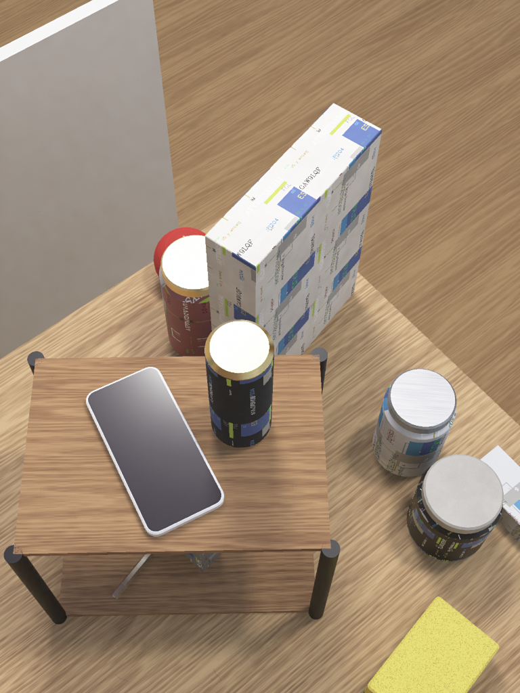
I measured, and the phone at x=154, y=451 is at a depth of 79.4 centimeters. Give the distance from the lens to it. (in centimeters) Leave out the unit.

79.4

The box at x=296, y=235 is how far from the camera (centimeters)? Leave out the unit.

85.1

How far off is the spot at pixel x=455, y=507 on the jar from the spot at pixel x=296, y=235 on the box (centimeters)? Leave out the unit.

30.5

